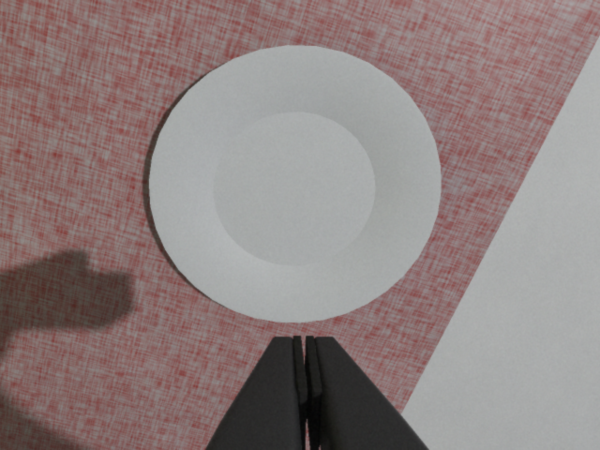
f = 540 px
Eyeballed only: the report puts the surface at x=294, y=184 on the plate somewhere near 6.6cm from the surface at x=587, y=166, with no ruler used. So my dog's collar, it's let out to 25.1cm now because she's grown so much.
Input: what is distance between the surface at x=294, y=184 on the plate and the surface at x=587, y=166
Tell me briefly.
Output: approx 21.4cm
